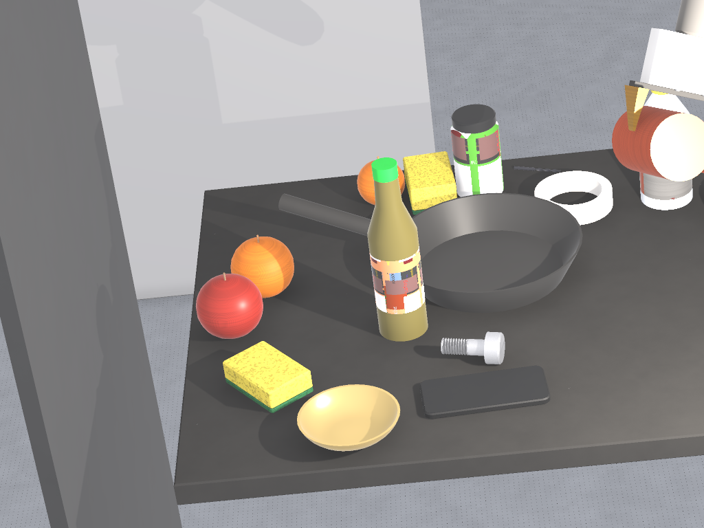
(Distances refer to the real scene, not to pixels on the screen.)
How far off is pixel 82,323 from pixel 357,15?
1.61 meters
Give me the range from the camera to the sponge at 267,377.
2.45 meters
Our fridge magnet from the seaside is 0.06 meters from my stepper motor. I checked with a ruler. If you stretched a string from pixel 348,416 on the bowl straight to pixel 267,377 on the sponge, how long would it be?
0.11 meters
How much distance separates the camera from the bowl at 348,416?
2.41 meters
